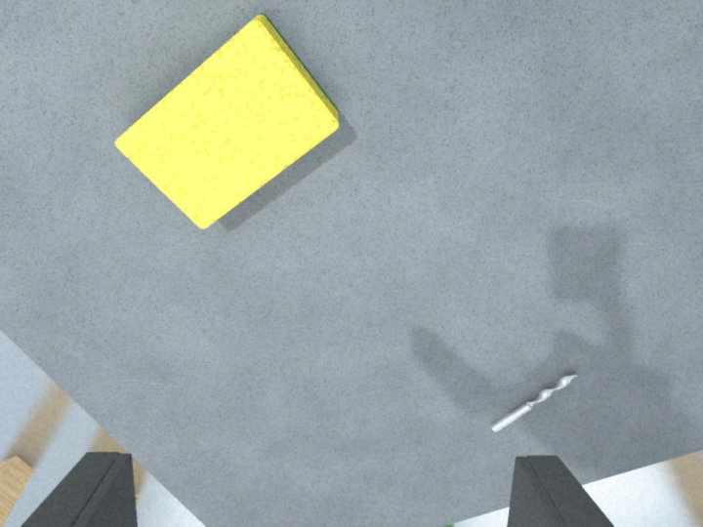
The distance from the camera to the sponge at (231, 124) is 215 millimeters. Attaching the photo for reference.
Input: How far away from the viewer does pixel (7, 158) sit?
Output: 243 millimeters.
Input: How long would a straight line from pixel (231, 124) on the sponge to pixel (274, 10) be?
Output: 50 millimeters.
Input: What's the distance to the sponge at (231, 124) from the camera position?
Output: 215 millimeters.
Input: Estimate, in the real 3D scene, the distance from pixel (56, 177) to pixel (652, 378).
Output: 354 millimeters.
